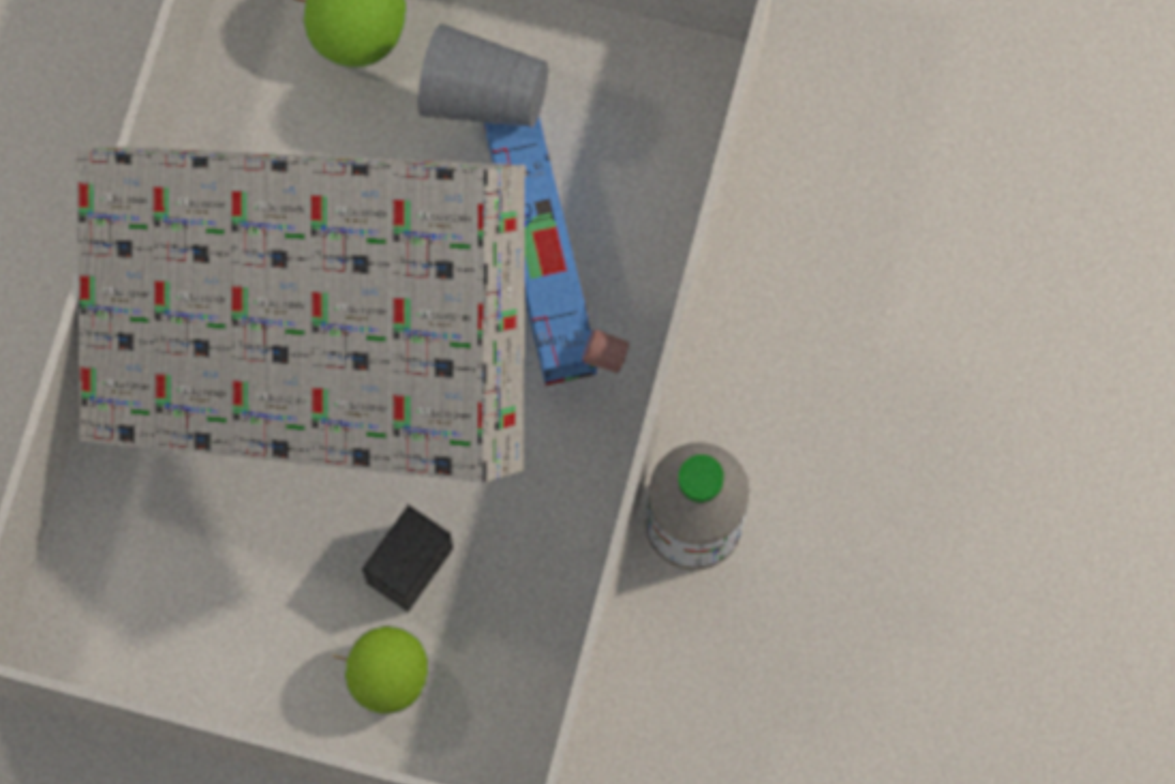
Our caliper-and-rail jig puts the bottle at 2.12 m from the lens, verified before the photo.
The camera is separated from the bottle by 2.12 m.
